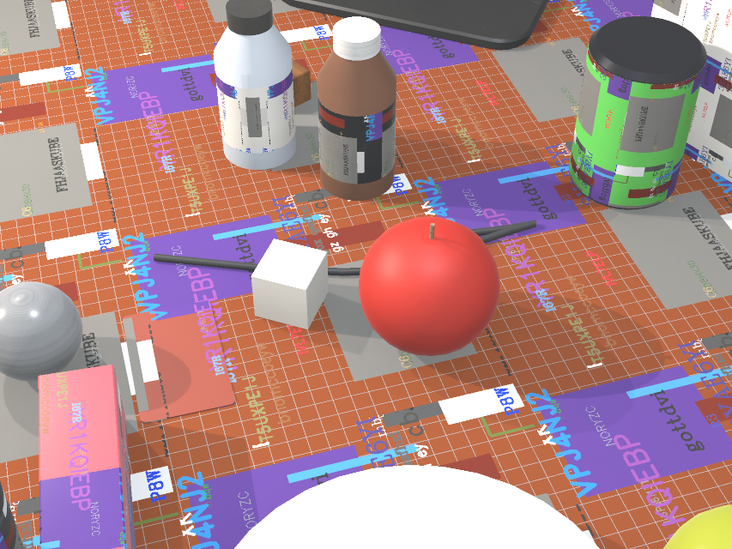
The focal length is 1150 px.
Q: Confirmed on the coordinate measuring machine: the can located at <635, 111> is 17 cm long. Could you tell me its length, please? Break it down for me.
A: Real size: about 17.0 cm (given)
No estimate is needed, so the answer is 17.0 cm.
